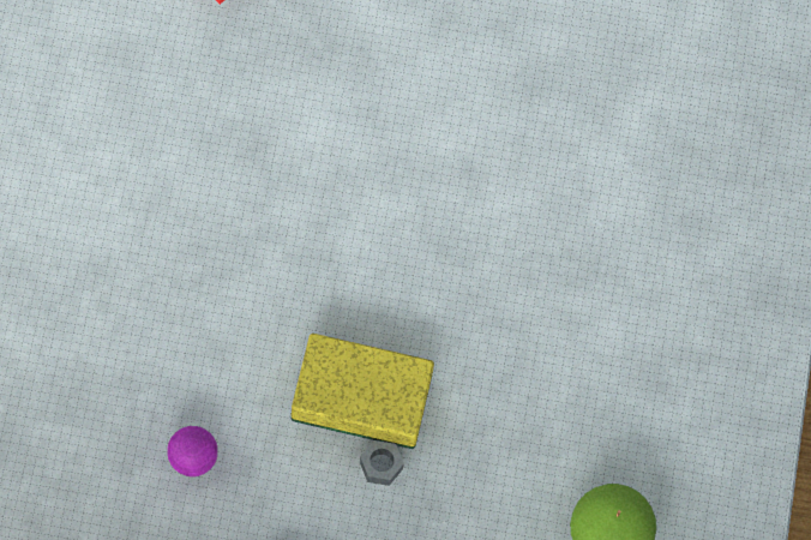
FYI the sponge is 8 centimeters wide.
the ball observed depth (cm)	277
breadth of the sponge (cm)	8
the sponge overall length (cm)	11
